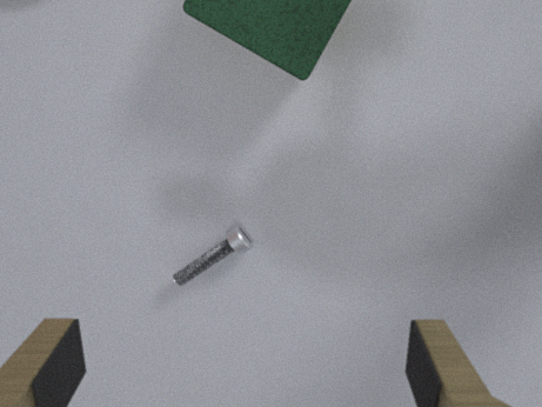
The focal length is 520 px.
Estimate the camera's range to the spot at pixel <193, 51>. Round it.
roughly 0.31 m
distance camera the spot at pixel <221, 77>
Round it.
roughly 0.31 m
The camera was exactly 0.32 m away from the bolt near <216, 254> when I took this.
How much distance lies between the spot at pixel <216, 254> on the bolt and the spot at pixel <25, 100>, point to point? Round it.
roughly 0.14 m
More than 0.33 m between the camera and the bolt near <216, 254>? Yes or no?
no
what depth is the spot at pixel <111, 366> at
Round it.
roughly 0.37 m
